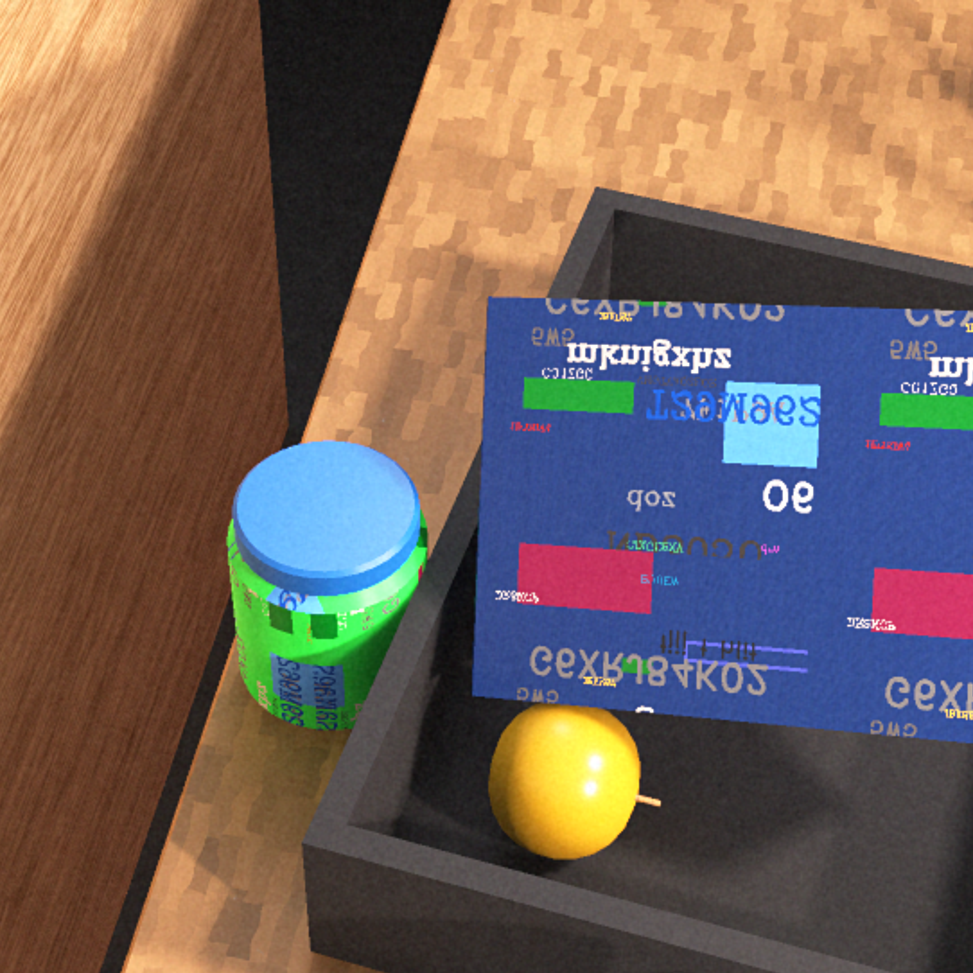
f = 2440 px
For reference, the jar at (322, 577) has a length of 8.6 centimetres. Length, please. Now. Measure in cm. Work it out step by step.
Real size ~ 8.6 cm (given)
So the length is 8.6 cm.
